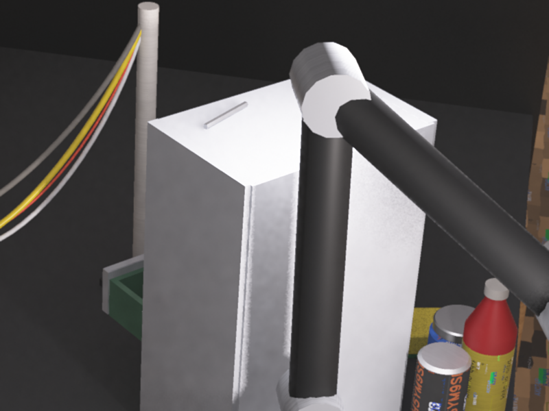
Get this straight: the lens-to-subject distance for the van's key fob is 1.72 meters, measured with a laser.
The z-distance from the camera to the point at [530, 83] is 2.85 meters.
